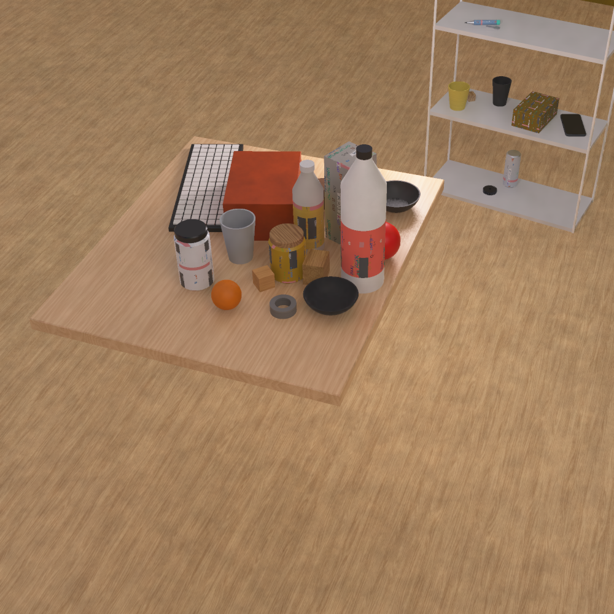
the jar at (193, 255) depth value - 188 cm
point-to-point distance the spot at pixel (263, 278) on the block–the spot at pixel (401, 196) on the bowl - 44 cm
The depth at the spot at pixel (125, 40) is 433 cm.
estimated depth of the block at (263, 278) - 181 cm
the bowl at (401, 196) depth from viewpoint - 205 cm
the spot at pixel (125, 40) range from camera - 433 cm
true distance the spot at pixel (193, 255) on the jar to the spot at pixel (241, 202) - 19 cm
